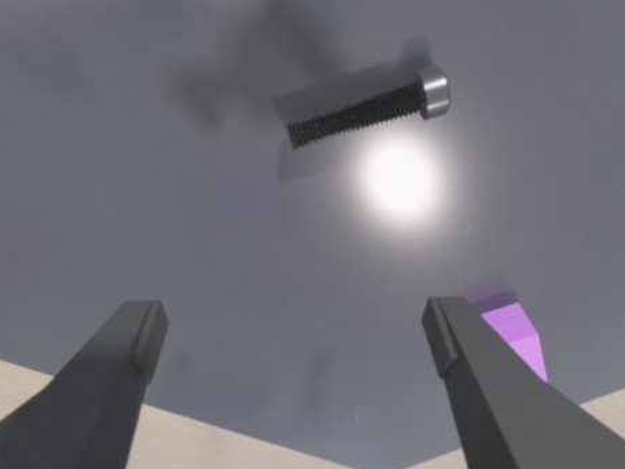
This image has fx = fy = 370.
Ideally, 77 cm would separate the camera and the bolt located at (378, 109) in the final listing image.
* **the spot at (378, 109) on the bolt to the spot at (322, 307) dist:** 11 cm
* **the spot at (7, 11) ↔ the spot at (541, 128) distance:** 18 cm
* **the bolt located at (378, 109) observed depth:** 12 cm
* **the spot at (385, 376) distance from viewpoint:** 25 cm
